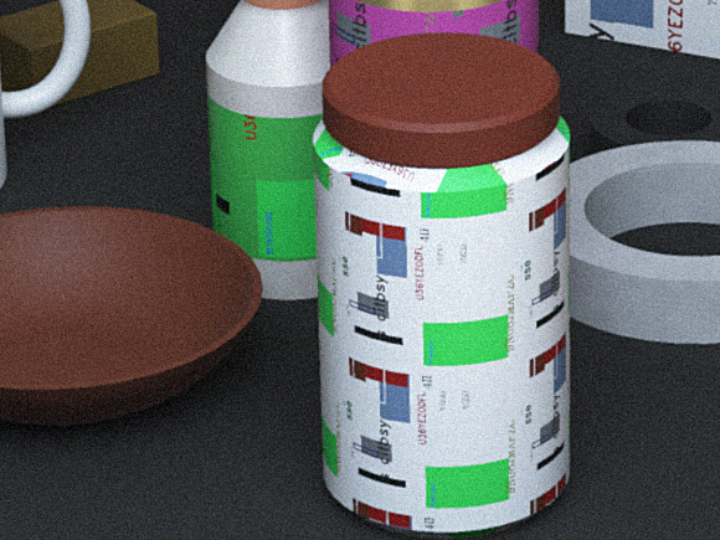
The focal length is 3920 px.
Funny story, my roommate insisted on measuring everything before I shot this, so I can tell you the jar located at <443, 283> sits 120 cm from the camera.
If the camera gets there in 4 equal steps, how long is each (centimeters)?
30 cm
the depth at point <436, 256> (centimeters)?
Roughly 119.6 cm
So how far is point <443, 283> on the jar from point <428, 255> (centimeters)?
Roughly 1.1 cm
